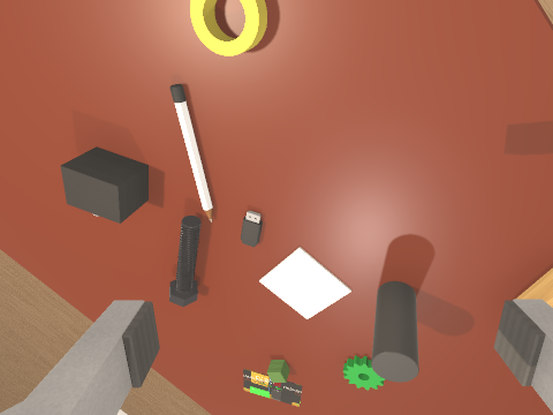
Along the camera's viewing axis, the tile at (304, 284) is 0.384 meters out.
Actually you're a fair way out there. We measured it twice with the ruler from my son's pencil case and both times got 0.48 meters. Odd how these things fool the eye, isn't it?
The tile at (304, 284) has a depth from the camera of 0.48 meters.
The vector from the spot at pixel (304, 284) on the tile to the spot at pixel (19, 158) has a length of 0.437 meters.
